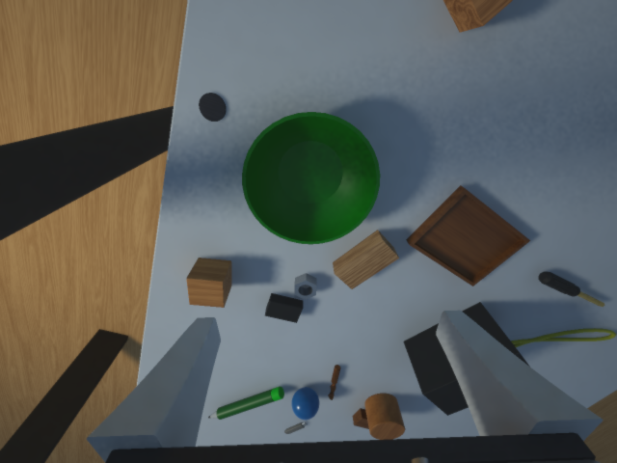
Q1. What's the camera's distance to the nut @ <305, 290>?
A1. 0.33m.

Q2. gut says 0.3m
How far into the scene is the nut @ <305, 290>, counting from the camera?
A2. 0.33m.

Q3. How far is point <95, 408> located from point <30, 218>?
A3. 2.14m.

